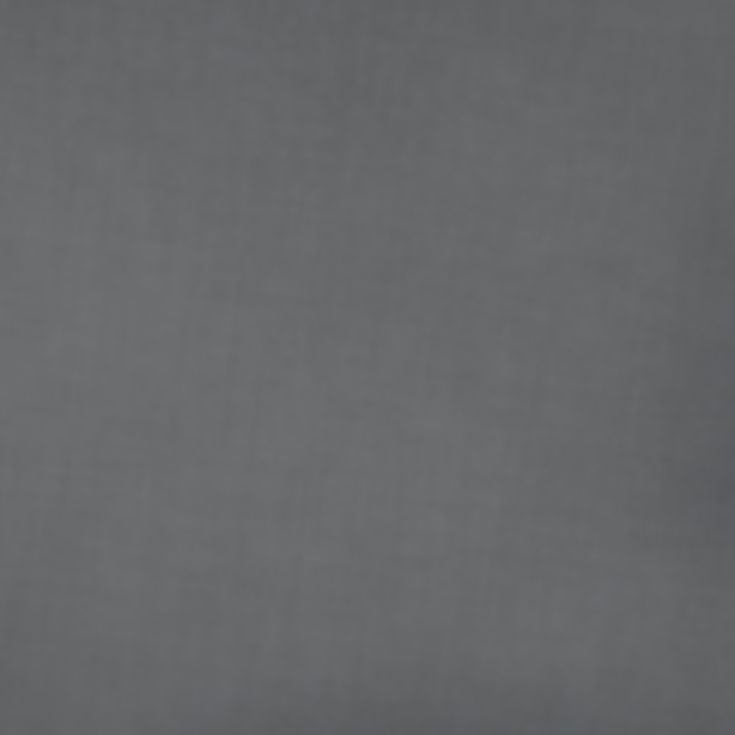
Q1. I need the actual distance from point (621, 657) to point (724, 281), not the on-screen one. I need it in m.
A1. 0.039 meters

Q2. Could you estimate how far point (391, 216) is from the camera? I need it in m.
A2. 0.097 meters

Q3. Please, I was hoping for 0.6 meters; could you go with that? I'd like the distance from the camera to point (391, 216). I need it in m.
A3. 0.097 meters

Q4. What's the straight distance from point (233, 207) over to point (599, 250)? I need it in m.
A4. 0.036 meters

